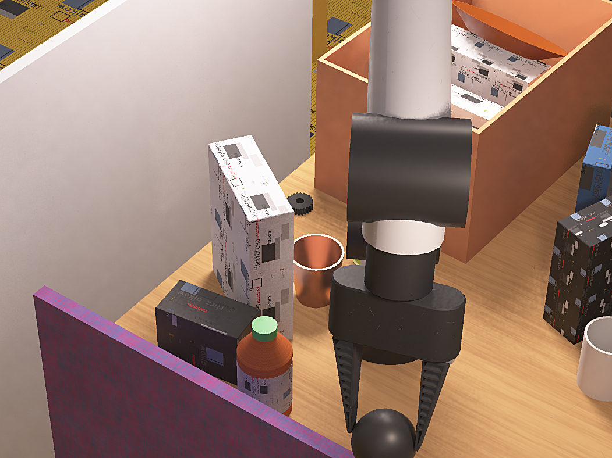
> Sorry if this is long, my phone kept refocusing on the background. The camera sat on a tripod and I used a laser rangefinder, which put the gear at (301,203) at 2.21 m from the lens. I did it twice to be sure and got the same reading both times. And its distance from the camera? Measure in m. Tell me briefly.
2.21 m from the camera.
